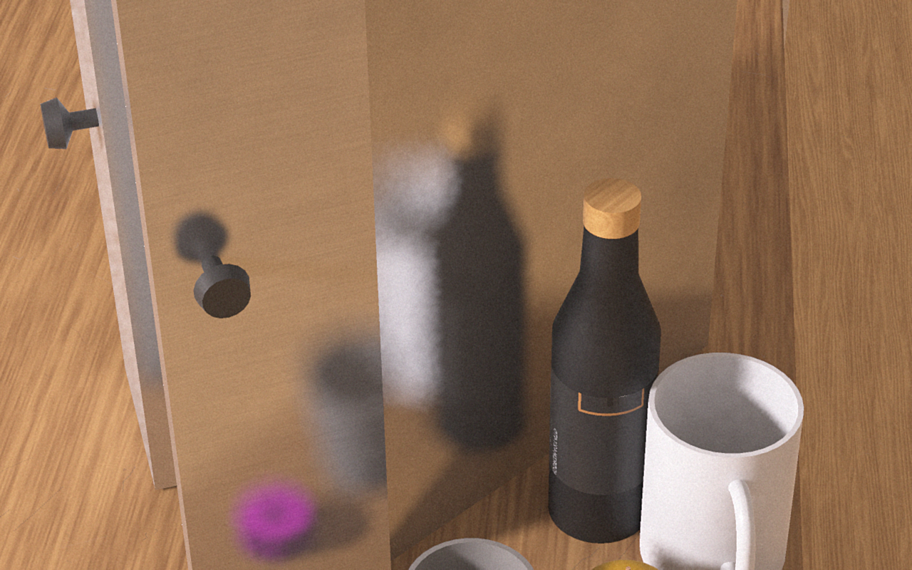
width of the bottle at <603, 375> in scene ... 2.3 inches
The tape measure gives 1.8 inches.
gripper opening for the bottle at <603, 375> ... 1.8 inches
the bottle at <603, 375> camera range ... 35.3 inches
